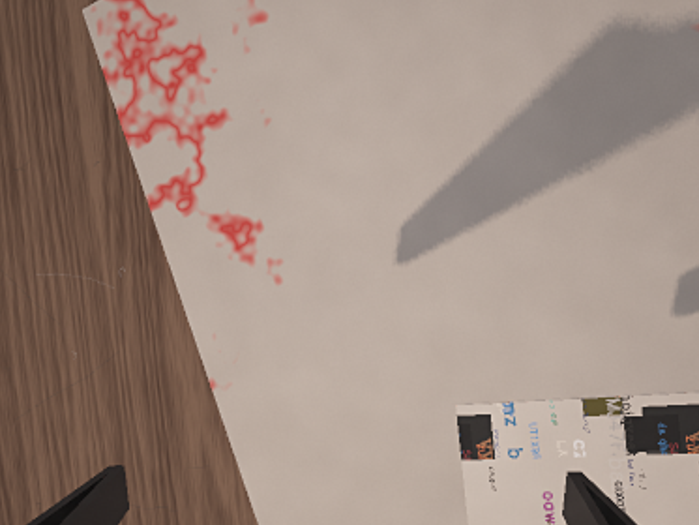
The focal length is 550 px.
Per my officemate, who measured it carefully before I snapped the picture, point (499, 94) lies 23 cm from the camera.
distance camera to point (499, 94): 23 cm
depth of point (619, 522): 12.2 cm
